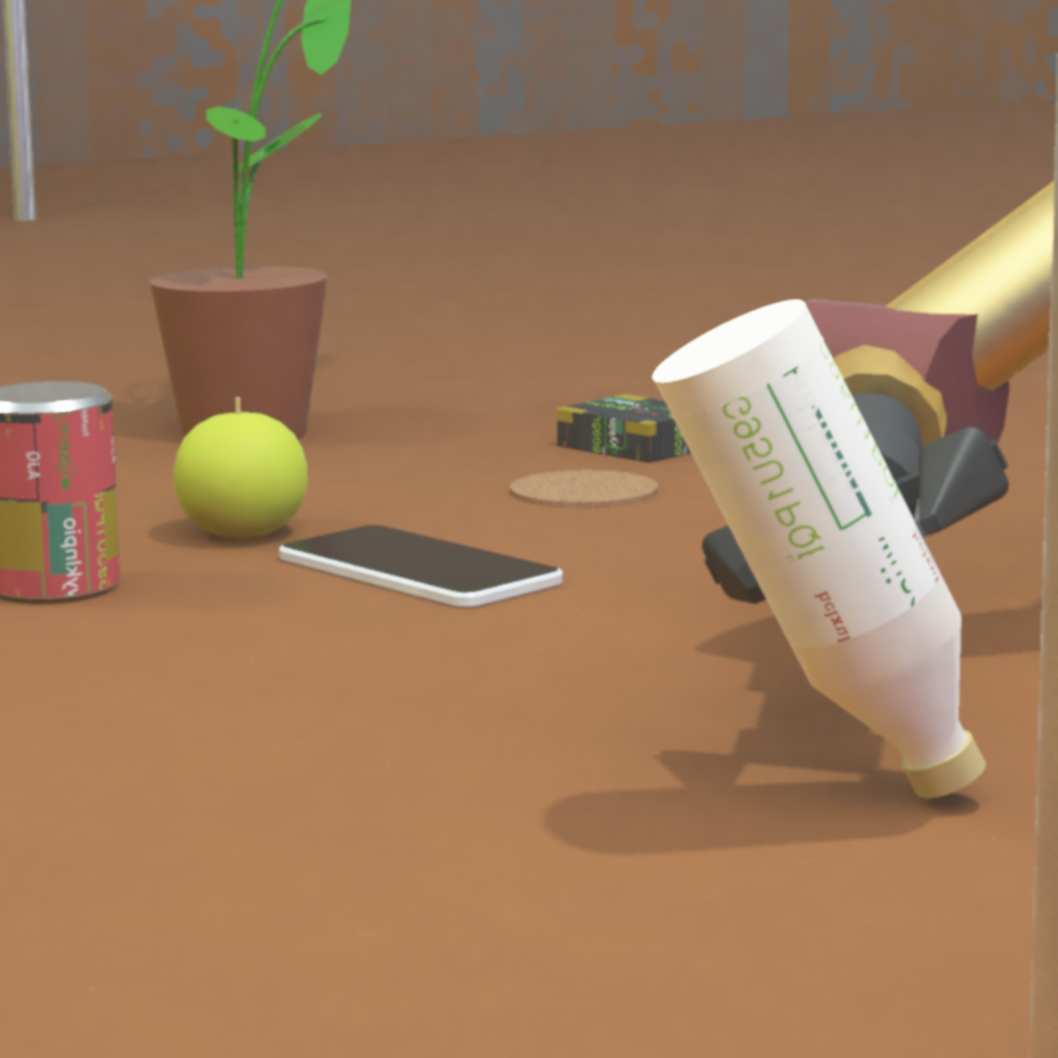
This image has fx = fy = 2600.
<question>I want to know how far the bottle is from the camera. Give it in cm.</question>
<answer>99.4 centimeters</answer>
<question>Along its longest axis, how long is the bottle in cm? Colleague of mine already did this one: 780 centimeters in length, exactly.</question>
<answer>I think there's been a mix-up: it looks like 20.6 centimeters, not 780 centimeters.</answer>
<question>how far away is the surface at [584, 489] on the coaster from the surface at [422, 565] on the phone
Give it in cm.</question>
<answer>22.4 centimeters</answer>
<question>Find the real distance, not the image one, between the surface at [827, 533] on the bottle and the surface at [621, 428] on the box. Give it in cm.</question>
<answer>72.2 centimeters</answer>
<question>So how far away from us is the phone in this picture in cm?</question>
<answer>142.2 centimeters</answer>
